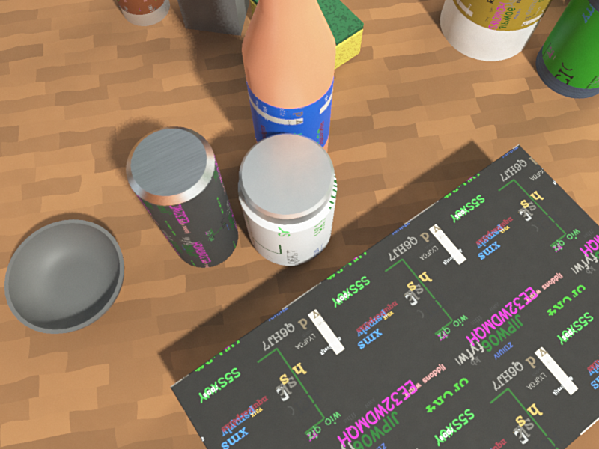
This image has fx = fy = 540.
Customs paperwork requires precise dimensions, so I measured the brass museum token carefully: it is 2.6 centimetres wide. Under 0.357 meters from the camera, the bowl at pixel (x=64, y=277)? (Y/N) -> N.
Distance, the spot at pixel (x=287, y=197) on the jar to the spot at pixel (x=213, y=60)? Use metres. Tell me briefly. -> Around 0.226 meters.
